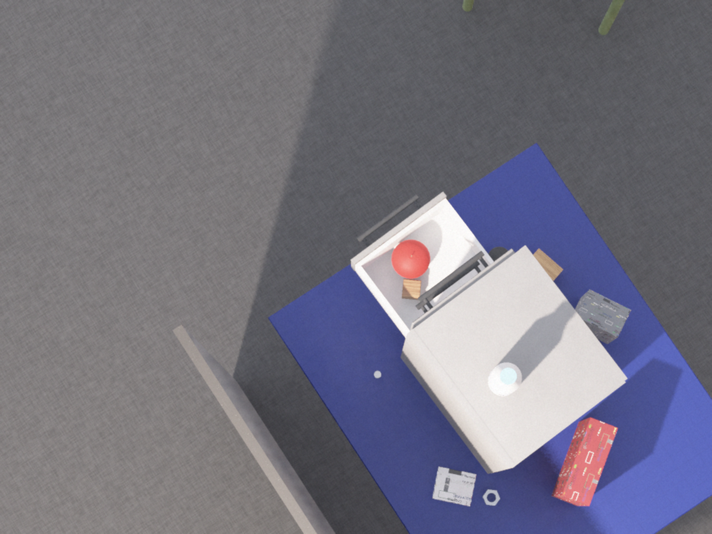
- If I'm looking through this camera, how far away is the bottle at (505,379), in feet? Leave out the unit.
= 10.6
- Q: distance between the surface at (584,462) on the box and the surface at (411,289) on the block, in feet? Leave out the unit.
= 1.6
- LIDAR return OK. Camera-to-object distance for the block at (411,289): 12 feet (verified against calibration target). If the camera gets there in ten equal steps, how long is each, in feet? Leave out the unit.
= 1.2
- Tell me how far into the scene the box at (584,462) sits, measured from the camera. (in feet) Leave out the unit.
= 11.8
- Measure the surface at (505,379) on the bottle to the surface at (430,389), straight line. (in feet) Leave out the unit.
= 1.7
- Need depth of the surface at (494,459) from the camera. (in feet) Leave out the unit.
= 11.2
